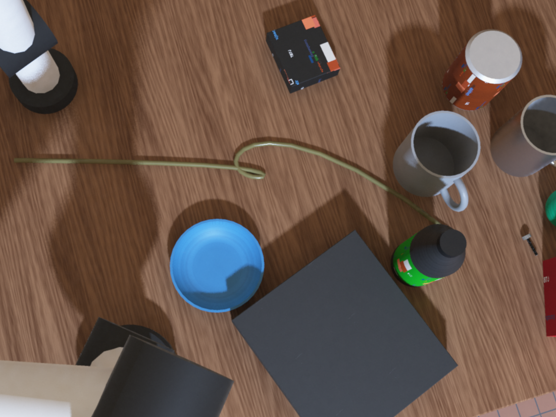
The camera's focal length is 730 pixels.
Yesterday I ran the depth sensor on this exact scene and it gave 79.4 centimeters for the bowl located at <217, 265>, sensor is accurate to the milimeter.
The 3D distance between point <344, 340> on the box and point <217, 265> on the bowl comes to 16 centimeters.
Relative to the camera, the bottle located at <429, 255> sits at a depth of 69.4 centimeters.
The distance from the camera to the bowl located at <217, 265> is 79.4 centimeters.
